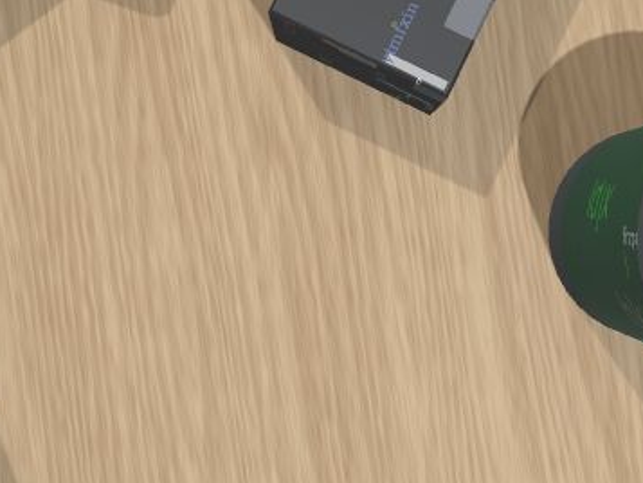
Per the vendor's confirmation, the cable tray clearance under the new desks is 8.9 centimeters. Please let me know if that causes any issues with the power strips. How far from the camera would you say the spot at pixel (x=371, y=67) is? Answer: Around 26.3 centimeters.
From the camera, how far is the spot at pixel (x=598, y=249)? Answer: Roughly 24.4 centimeters.
